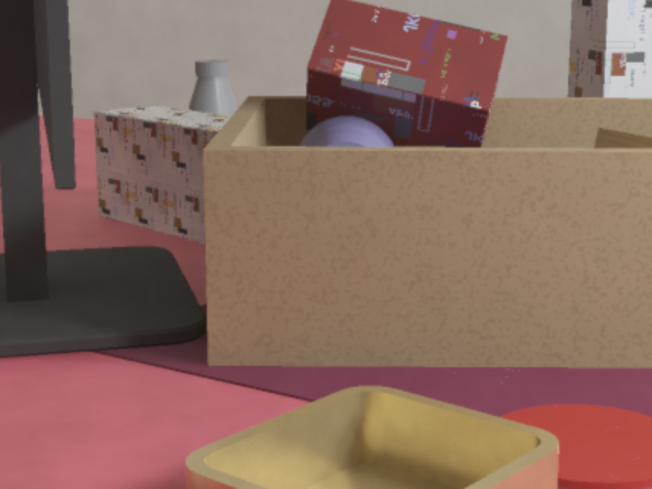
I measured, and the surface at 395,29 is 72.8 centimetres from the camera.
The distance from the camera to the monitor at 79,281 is 72.2 centimetres.
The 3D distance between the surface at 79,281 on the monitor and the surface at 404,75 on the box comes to 22.2 centimetres.
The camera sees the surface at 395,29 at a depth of 72.8 centimetres.
